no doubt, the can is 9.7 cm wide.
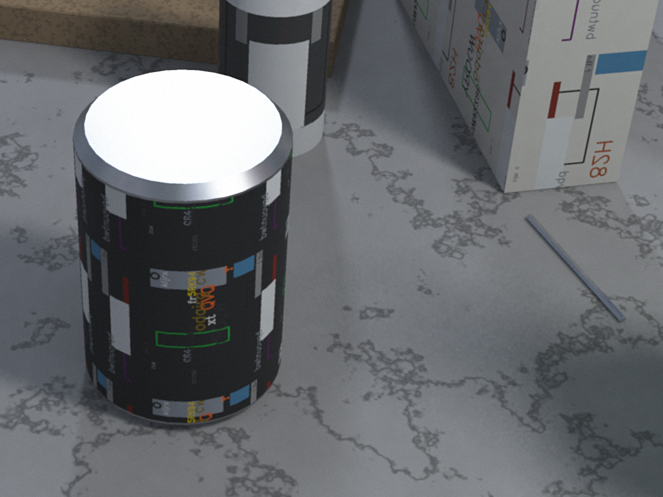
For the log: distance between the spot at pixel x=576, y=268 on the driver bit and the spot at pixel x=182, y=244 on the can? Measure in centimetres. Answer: About 27.7 cm
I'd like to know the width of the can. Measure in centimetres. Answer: 9.7 cm
